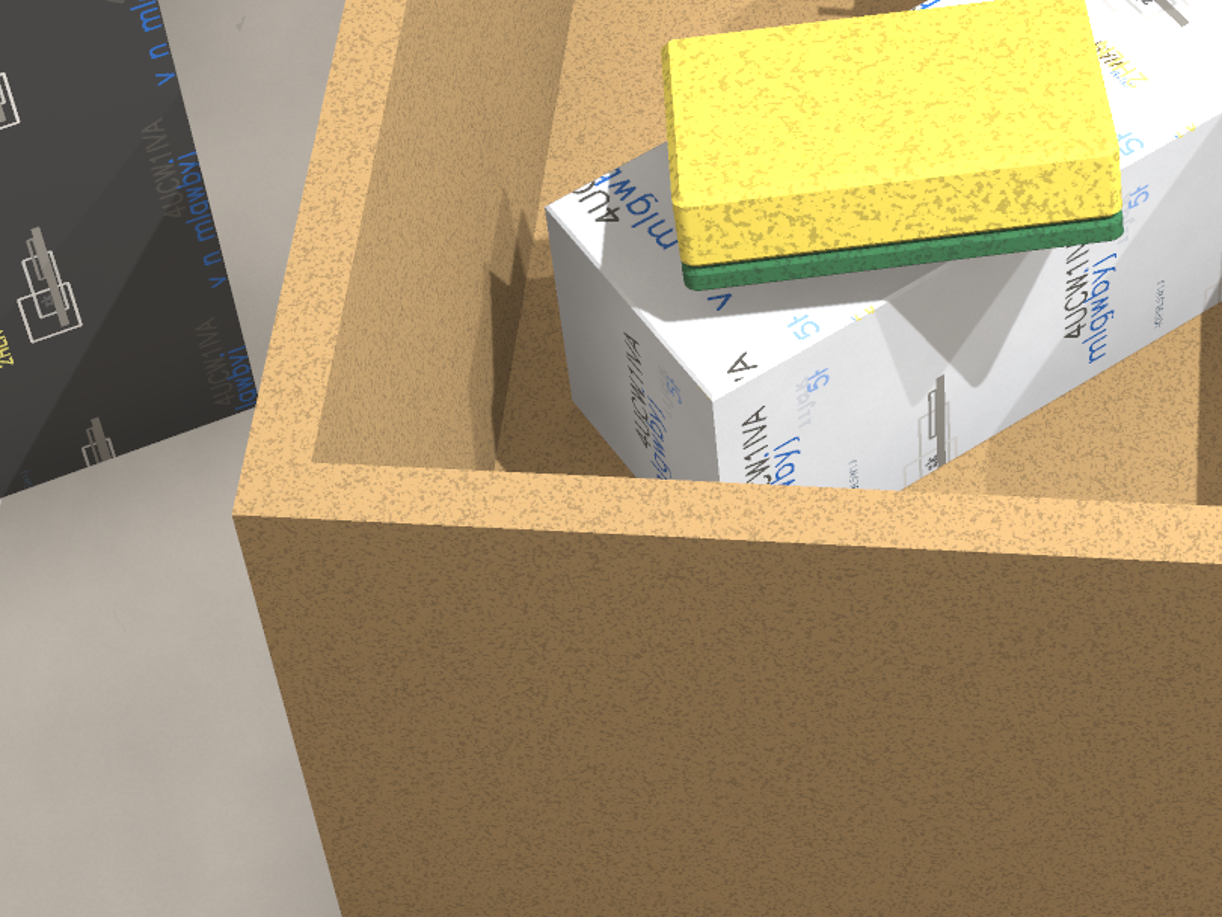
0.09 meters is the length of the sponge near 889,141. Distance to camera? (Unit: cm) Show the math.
Real size: about 9.0 cm (your figure)
Edge pixels: (670, 167), (1111, 113)
Apparent size = sqrt((1111 - 670)^2 + (167 - 113)^2) = 444 px
Focal length: about 3700 px
Depth = focal length * real size / apparent size = 3700 * 9.0 / 444 = 75.0 cm
